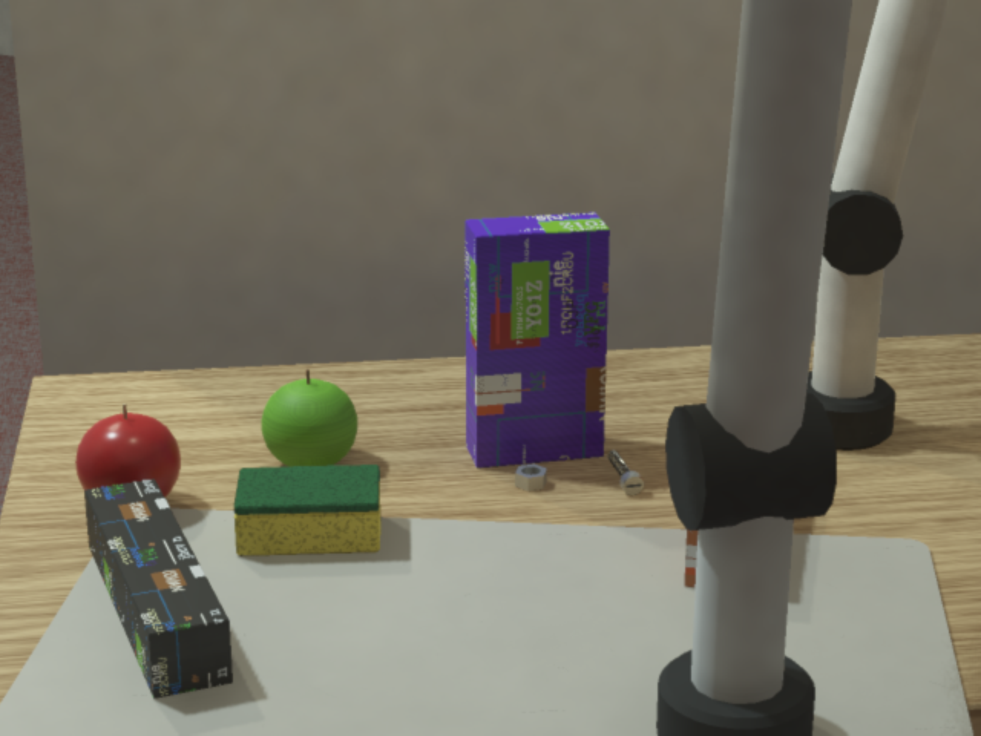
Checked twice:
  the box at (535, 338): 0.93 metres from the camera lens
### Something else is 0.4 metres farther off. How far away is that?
1.33 metres

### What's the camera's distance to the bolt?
about 0.92 metres

